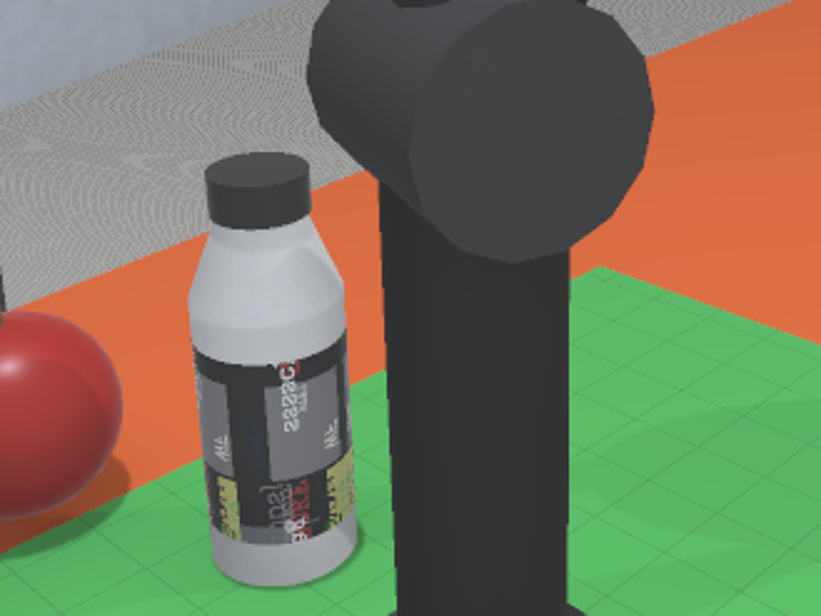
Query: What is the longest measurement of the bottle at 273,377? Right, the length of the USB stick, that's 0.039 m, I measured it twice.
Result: Probably 0.133 m.
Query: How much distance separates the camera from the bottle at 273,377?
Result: About 0.39 m.
